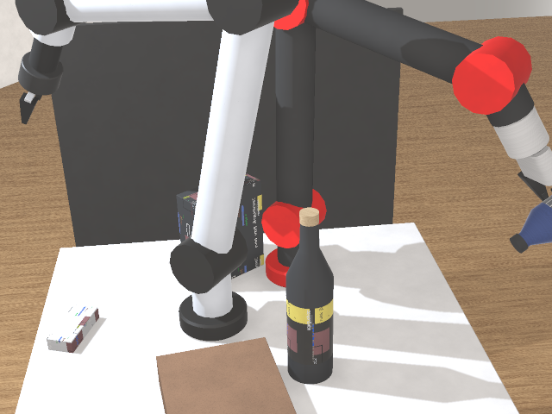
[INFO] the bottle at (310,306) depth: 4 ft
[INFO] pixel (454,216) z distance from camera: 10.5 ft
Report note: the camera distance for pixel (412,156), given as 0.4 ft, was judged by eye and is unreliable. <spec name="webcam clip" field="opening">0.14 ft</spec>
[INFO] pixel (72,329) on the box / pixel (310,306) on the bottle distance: 1.5 ft
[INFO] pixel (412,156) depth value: 12.2 ft
